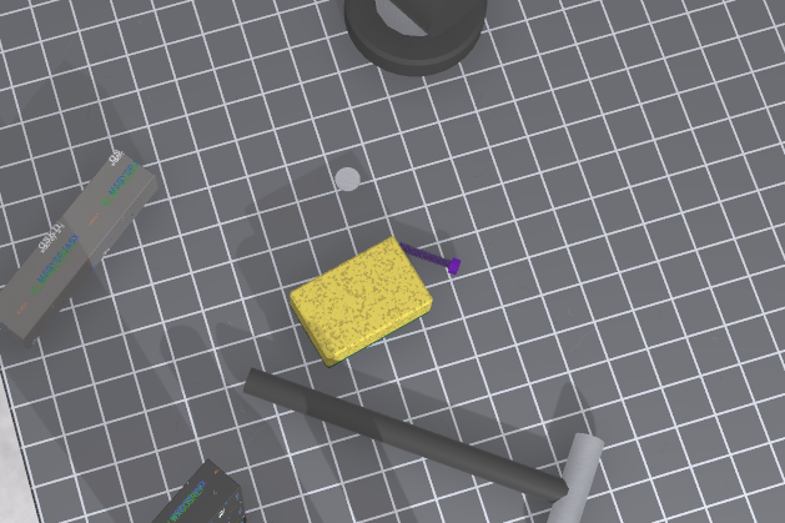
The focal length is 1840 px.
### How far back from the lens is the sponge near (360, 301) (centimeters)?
about 166 centimetres

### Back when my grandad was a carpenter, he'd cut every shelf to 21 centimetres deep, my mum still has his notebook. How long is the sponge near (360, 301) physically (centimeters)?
about 11 centimetres

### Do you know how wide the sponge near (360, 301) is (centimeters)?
about 8 centimetres

